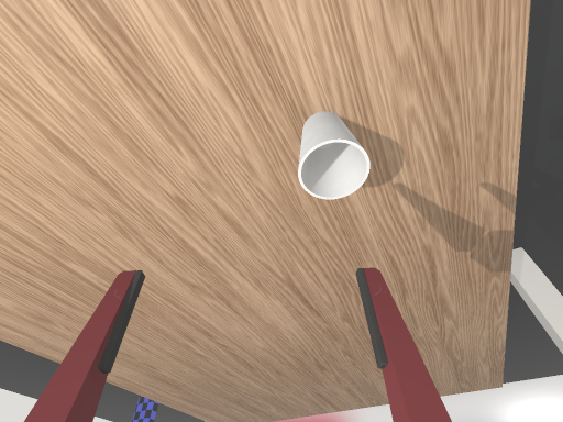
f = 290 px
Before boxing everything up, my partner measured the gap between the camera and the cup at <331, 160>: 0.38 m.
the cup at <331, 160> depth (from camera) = 0.38 m
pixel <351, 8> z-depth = 0.298 m
